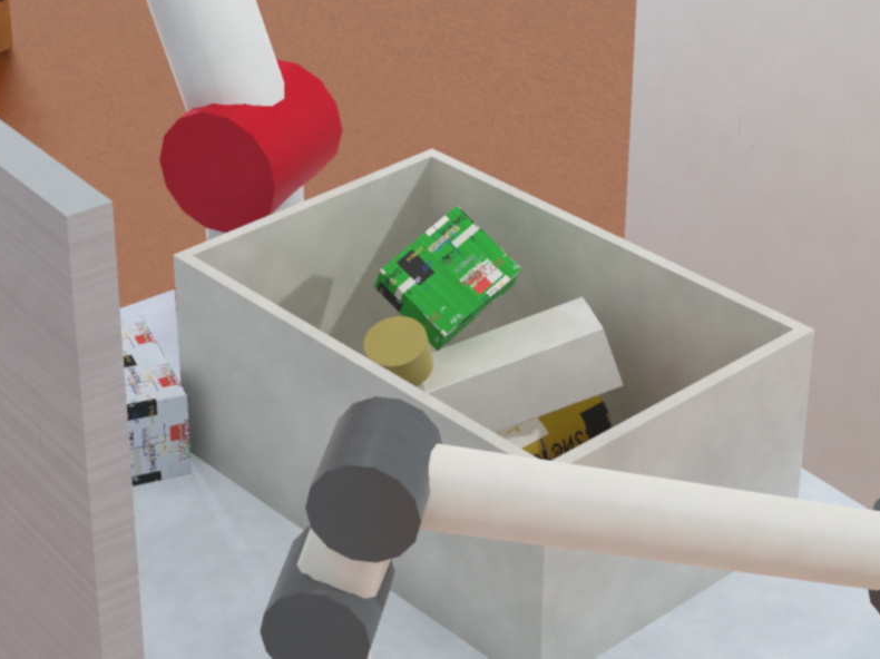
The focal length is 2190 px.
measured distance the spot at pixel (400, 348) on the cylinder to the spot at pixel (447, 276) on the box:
0.3 ft
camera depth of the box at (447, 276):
5.3 ft
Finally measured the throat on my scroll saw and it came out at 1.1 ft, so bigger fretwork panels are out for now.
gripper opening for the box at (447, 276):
0.3 ft
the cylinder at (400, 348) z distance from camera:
5.1 ft
